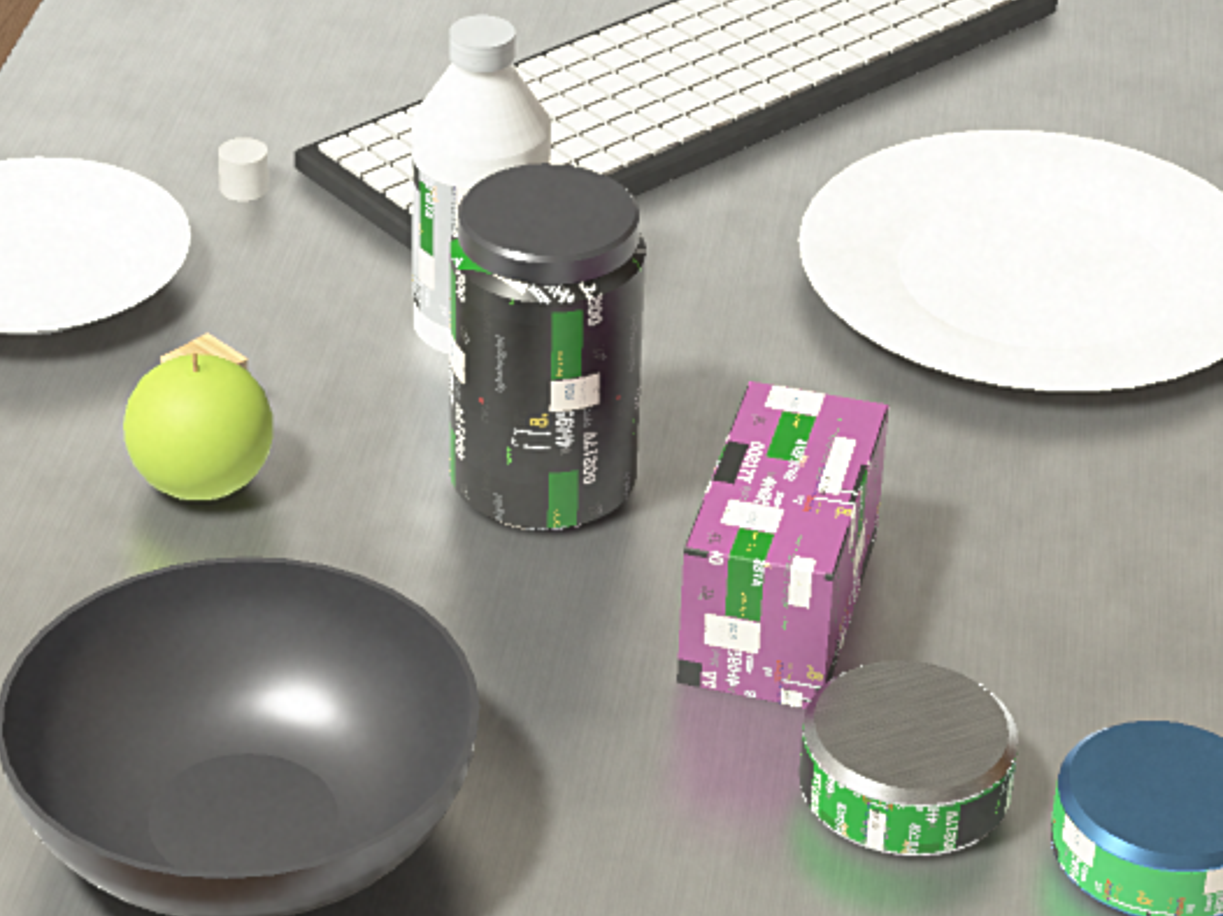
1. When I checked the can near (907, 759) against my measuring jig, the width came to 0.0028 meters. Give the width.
I think there's been a mix-up: it looks like 0.08 meters, not 0.0028 meters.
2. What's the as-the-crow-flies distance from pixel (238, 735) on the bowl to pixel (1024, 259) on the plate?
0.51 meters.
